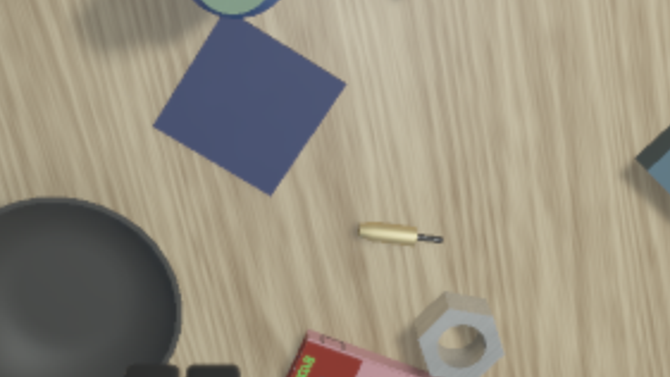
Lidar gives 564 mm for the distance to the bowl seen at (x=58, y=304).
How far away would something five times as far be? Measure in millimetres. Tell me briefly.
That comes to 2820 mm.
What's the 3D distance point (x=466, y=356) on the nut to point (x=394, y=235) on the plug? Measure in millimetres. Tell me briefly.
The distance from point (x=466, y=356) on the nut to point (x=394, y=235) on the plug is 78 mm.
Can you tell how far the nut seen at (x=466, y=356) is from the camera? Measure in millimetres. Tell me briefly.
The camera sees the nut seen at (x=466, y=356) at a depth of 579 mm.
